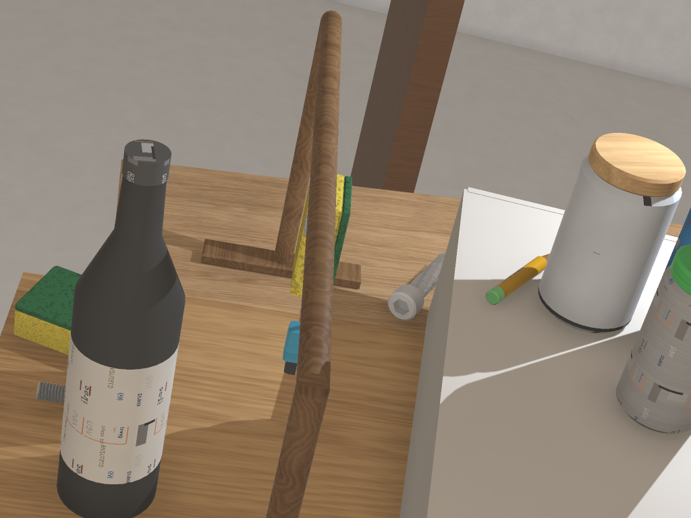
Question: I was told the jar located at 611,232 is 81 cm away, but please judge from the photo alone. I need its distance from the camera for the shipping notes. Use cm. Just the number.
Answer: 94.7

